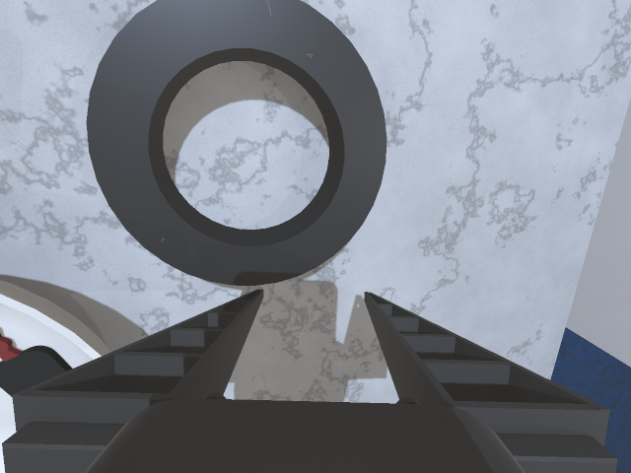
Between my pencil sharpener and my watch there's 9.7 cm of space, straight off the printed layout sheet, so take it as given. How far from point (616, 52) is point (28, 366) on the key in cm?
35 cm.
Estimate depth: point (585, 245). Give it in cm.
22 cm.
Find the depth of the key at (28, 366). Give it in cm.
14 cm.
